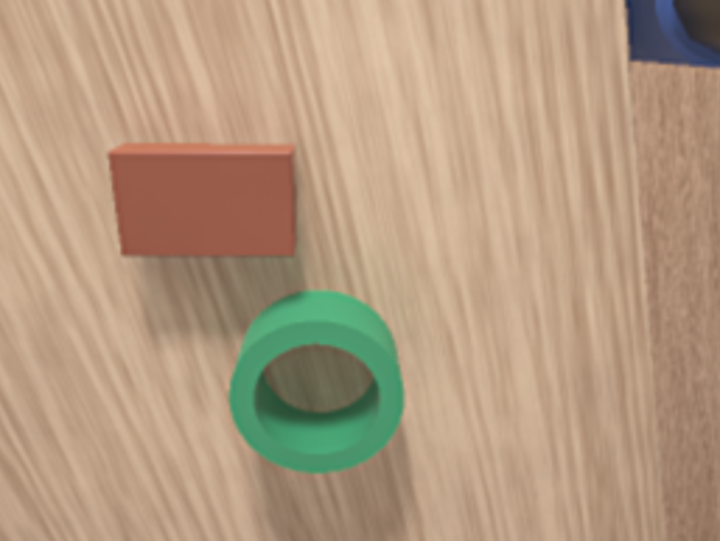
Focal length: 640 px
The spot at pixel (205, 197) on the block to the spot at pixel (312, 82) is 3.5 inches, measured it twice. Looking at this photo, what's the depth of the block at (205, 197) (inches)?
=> About 14 inches.
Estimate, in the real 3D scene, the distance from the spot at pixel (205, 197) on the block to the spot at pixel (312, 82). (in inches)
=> 3.5 inches.
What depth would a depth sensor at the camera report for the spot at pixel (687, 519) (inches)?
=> About 54.1 inches.
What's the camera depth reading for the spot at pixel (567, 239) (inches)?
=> About 15.9 inches.
